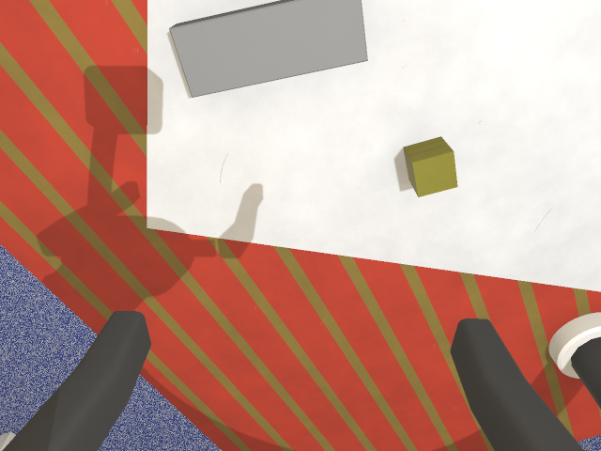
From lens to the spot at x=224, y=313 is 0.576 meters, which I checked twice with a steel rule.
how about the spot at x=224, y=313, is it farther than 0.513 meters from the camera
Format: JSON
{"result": true}
